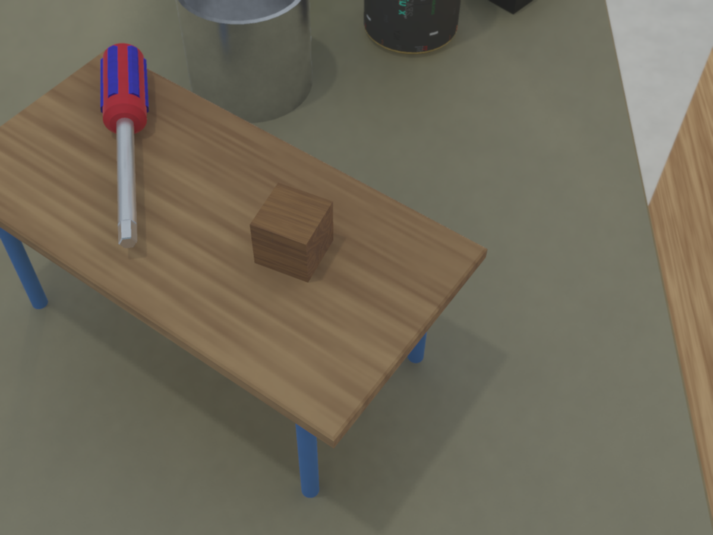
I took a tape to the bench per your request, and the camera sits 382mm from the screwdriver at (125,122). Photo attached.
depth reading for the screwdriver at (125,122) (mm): 382
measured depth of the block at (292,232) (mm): 334
